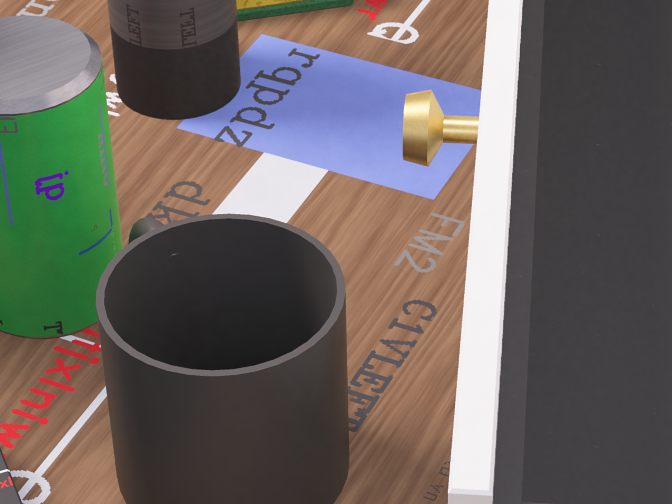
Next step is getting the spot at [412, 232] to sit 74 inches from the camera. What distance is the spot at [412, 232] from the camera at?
36.4 inches
